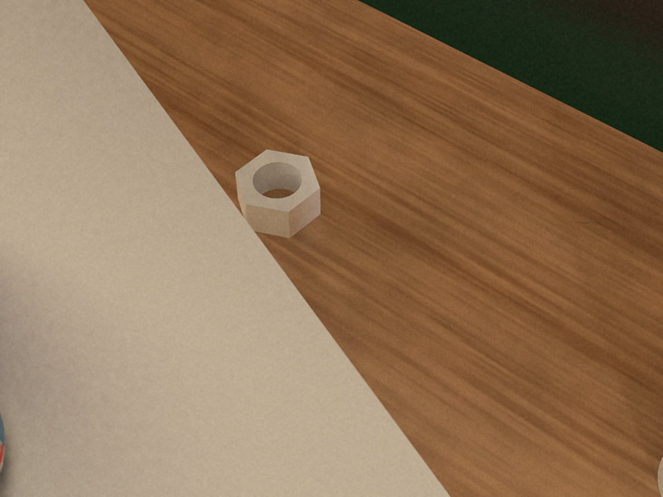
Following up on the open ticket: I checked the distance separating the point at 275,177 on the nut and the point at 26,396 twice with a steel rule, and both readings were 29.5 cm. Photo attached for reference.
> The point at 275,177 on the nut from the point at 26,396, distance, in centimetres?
29.5 cm.
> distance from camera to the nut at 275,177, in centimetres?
About 57.6 cm.
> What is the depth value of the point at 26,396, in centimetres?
About 29.6 cm.
